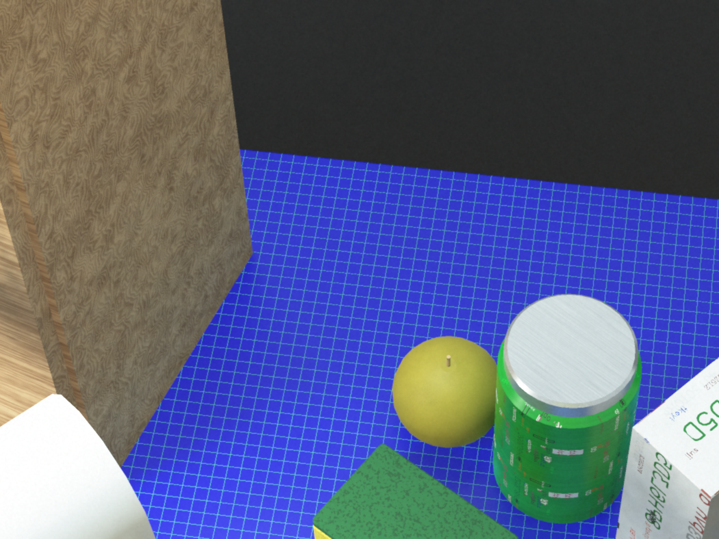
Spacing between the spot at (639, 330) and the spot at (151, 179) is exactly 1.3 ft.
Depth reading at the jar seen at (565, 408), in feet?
4.4 ft.
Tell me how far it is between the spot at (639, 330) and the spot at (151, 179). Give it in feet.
1.3 ft.
